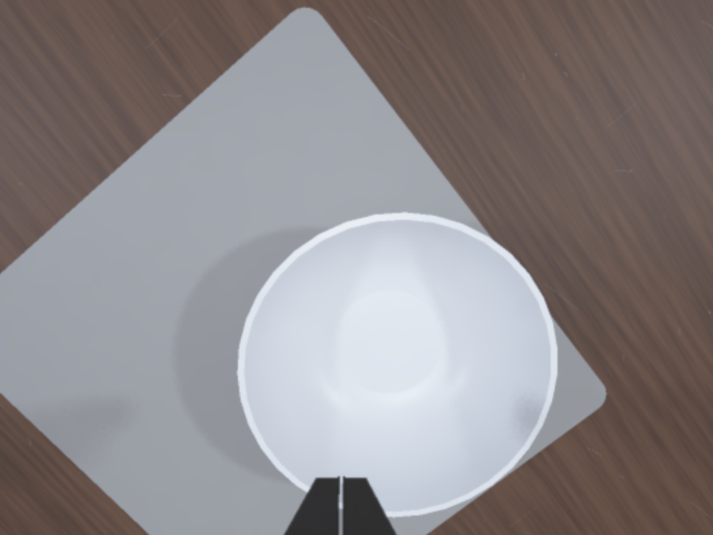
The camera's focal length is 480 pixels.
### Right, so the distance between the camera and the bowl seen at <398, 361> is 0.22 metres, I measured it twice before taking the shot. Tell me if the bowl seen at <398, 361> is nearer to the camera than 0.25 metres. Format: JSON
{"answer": true}

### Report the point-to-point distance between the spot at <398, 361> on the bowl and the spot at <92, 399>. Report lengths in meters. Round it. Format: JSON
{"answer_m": 0.14}

